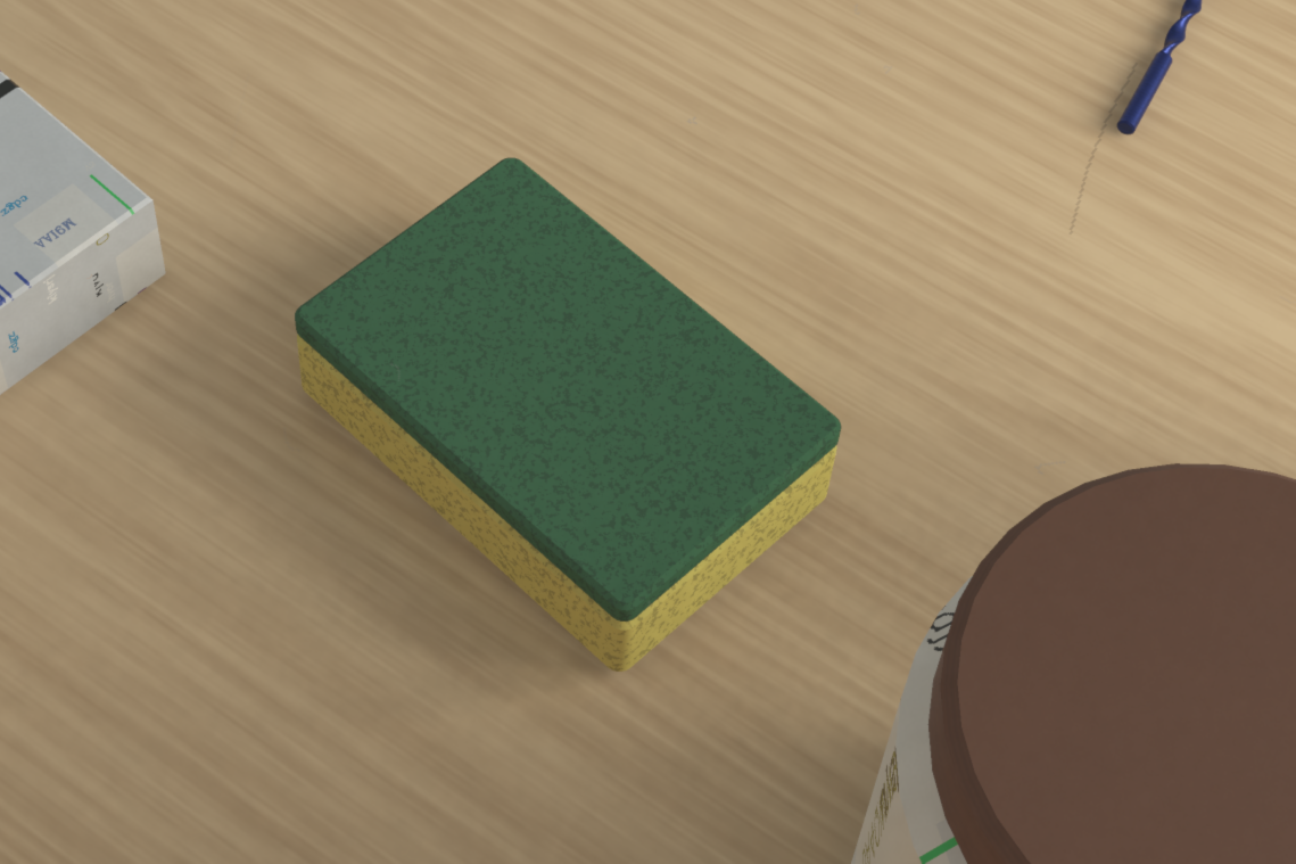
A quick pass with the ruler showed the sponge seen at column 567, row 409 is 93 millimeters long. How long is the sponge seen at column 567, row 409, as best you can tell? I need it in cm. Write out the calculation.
Physical size ~ 9.3 cm (your figure)
No estimate is needed, so the answer is 9.3 cm.
